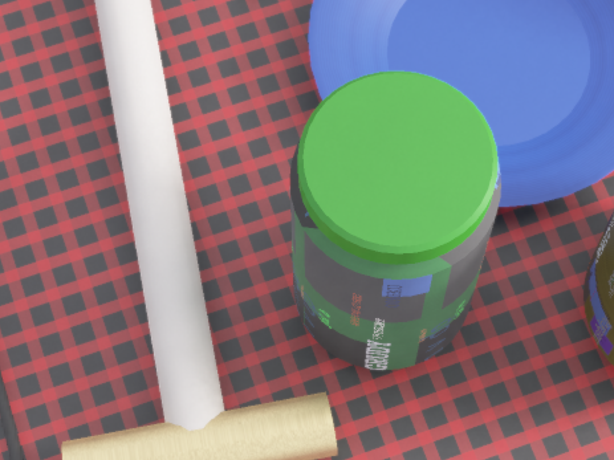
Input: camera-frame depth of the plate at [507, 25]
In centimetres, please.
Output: Roughly 73.5 centimetres.
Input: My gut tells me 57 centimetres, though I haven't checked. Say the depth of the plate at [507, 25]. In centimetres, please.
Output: Somewhere near 73.5 centimetres.
